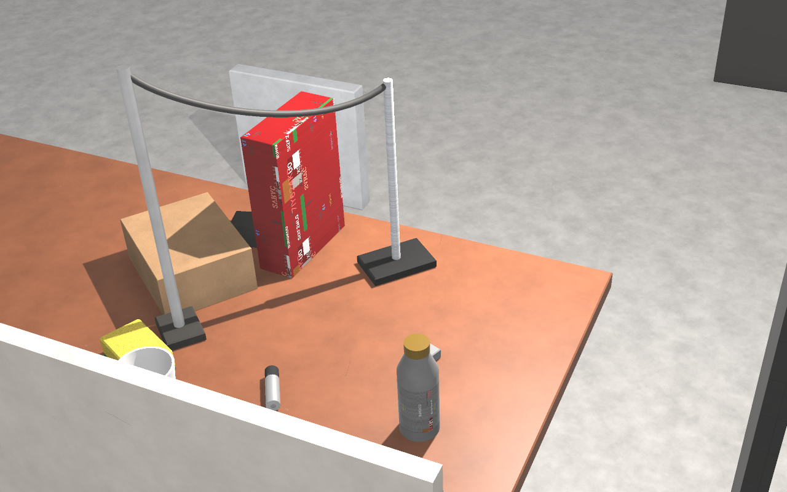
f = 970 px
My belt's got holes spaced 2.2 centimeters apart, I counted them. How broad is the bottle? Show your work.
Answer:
Distance from the camera ~ 111.5 cm
Opposite edges: (397, 388), (438, 387)
Size in the image = sqrt((438 - 397)**2 + (388 - 387)**2) = 41 px
Real size = distance from the camera * size in the image / focal length = 111.5 * 41 / 970 = 4.7 cm
